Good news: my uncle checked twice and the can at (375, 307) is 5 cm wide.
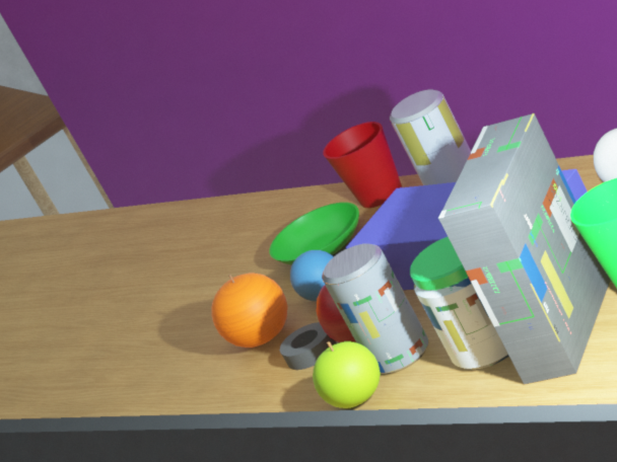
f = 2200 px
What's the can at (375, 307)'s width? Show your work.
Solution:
Real span = 5.0 cm (from the question)
There's nothing to calculate: the width is 5.0 cm.
